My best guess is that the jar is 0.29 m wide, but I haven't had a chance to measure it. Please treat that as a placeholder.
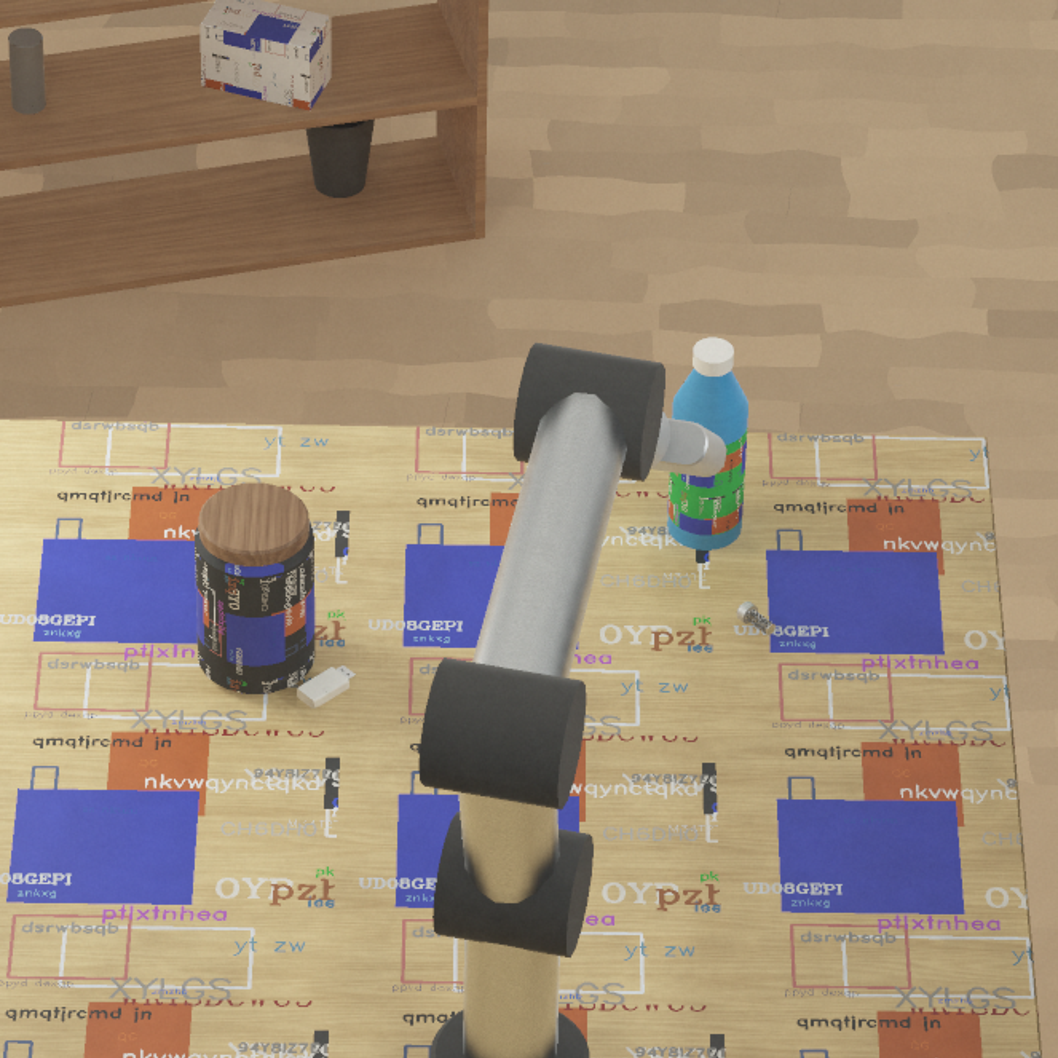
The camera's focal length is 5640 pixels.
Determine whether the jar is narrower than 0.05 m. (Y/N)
N
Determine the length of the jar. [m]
0.16 m
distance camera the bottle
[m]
4.19 m
